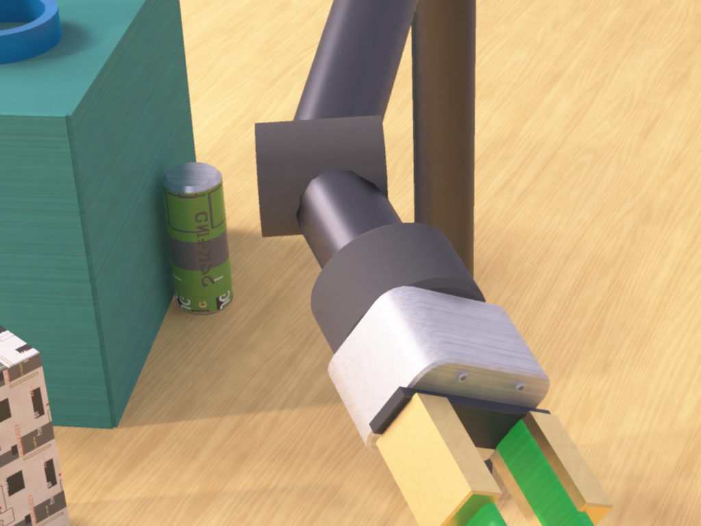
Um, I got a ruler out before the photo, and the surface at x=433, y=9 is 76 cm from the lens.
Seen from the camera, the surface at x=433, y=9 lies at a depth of 76 cm.
